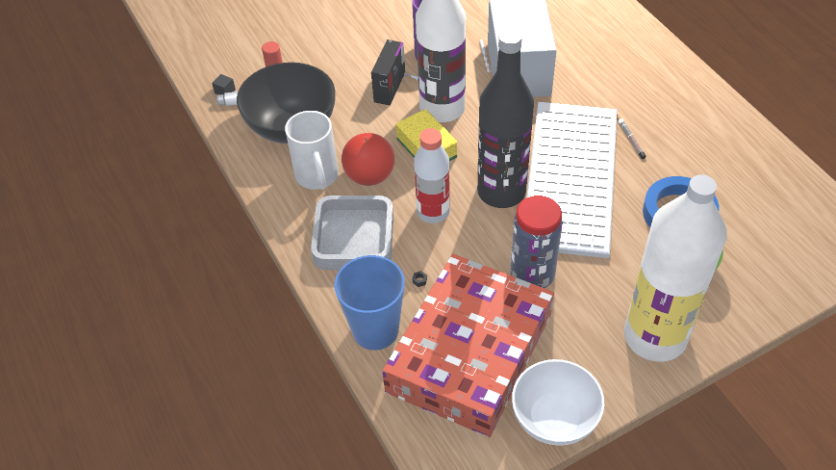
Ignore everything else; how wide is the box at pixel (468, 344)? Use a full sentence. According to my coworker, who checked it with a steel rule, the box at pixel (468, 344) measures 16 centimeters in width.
The span of the box at pixel (468, 344) from edge to edge is 16 centimeters.
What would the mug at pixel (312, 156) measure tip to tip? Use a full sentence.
The longest visible dimension of the mug at pixel (312, 156) is 13 centimeters.
